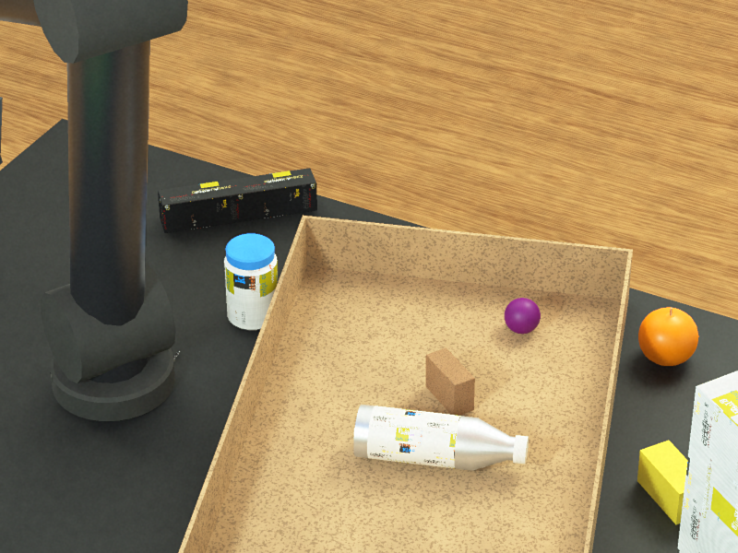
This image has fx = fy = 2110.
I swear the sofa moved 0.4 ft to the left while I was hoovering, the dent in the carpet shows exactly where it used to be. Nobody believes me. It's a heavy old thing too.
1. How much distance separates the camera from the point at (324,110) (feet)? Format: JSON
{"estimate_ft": 14.5}
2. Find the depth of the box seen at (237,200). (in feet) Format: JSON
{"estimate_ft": 8.7}
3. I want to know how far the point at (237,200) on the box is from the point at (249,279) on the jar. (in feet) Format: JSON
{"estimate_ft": 0.8}
